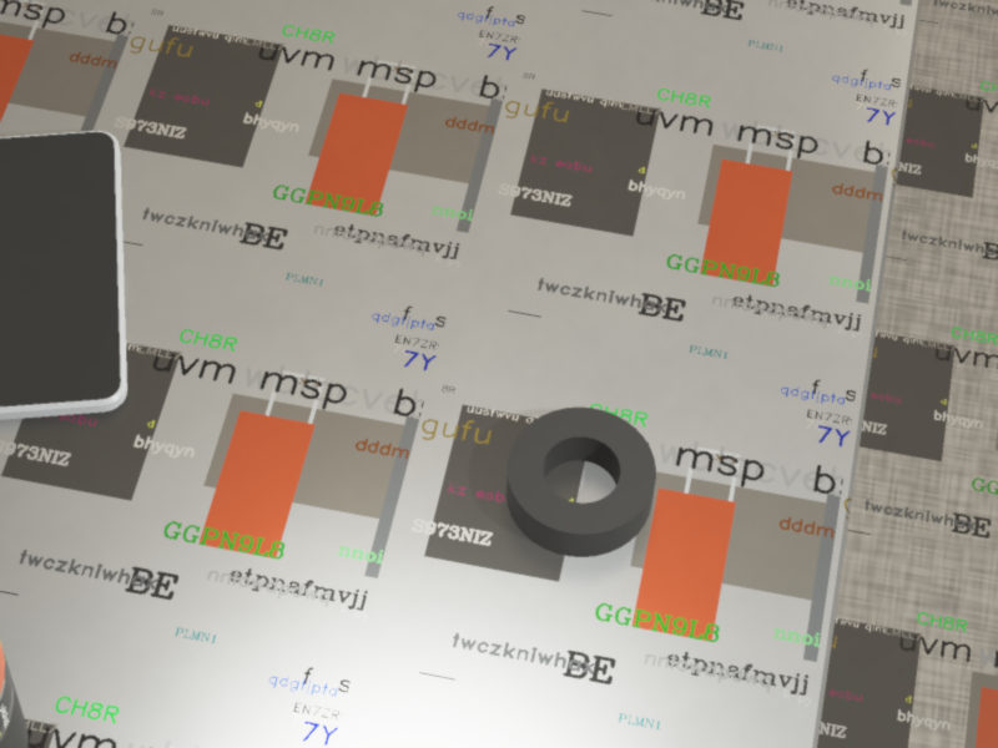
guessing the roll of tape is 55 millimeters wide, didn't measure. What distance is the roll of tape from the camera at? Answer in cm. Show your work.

Real size ≈ 6.1 cm
Edges: (506, 475), (654, 489)
Apparent size = √((654 − 506)² + (489 − 475)²) = 149 px
Focal length ≈ 2430 px
Depth = focal length × real size ÷ apparent size = 2430 × 6.1 ÷ 149 = 99.5 cm
